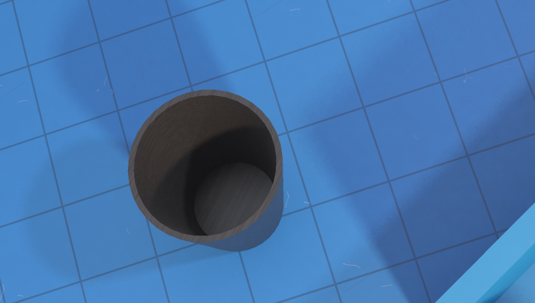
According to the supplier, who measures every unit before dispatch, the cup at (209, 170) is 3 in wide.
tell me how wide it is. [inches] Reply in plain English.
The width of the cup at (209, 170) is 3 in.
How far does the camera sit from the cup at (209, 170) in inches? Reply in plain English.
Measured from the camera, the cup at (209, 170) is 24 in away.
